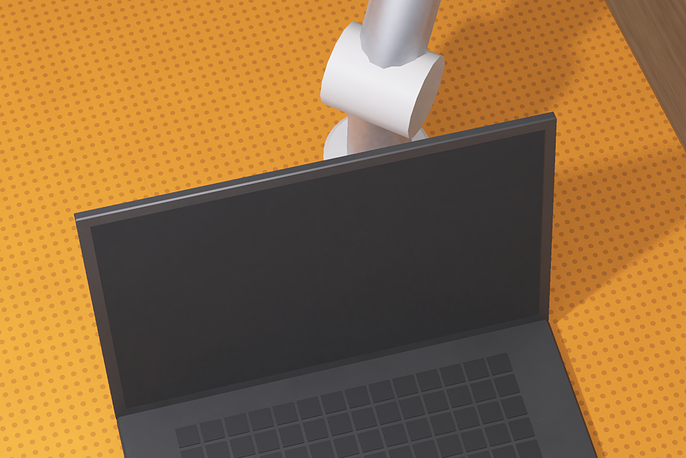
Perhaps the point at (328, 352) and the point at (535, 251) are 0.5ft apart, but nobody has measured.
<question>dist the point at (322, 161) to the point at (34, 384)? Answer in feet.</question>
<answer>1ft.</answer>
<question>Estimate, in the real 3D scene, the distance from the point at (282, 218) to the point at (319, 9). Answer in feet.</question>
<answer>1.2ft.</answer>
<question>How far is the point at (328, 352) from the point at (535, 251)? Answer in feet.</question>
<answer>0.6ft.</answer>
